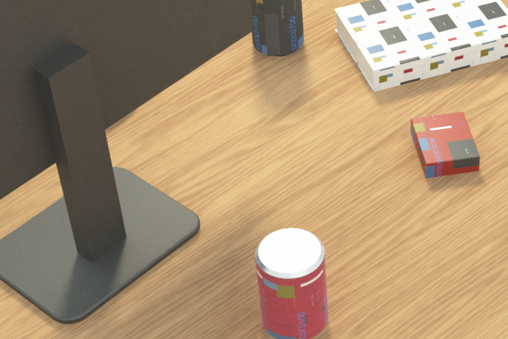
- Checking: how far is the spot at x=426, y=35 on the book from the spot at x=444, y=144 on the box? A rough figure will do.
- 21 cm
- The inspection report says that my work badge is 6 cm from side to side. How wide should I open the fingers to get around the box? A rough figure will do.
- 7 cm
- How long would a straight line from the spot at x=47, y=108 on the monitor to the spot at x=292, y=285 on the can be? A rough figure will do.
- 32 cm
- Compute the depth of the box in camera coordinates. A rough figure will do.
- 162 cm
